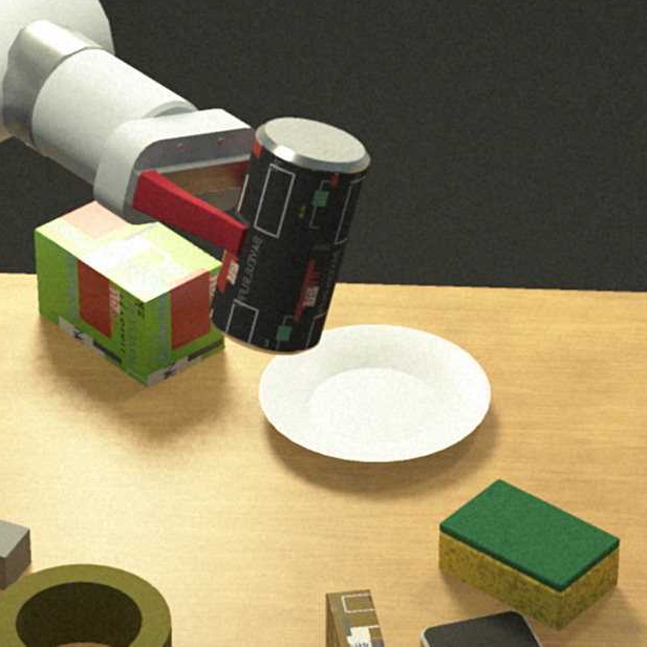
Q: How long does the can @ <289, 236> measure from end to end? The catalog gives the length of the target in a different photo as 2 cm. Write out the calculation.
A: Distance from the camera ≈ 213.1 cm
Endpoints: (258, 350), (319, 123)
Size in pixels = √((319 - 258)² + (350 - 123)²) = 235 px
Focal length ≈ 3770 px
True size = distance from the camera × size in pixels / focal length = 213.1 × 235 / 3770 = 13.3 cm
